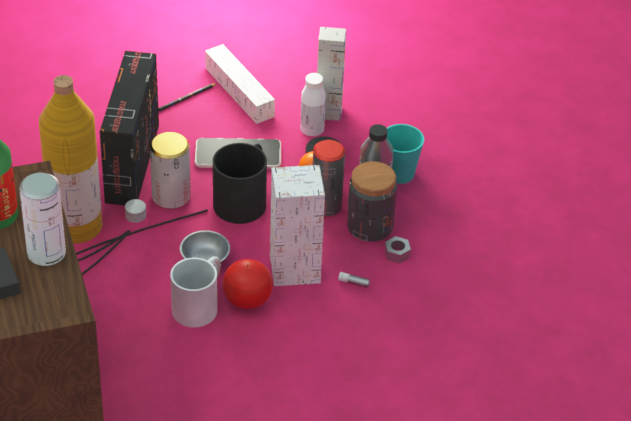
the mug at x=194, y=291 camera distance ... 8.8 ft
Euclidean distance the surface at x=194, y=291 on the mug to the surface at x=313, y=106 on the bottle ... 1.6 ft
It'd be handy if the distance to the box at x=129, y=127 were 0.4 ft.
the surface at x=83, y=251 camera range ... 9.3 ft
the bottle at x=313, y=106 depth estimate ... 9.9 ft
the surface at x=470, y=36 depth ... 10.8 ft
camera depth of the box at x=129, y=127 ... 9.2 ft
